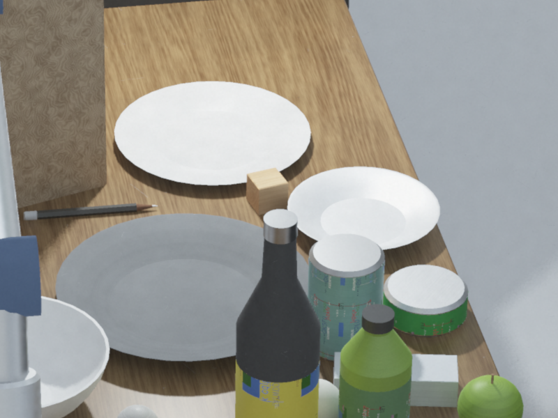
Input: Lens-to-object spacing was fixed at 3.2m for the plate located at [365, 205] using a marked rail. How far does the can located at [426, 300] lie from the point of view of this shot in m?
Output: 3m.
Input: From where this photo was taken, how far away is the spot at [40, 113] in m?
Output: 3.1m.
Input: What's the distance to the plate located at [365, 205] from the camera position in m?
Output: 3.2m.
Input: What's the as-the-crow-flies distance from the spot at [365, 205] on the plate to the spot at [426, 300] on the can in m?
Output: 0.2m.
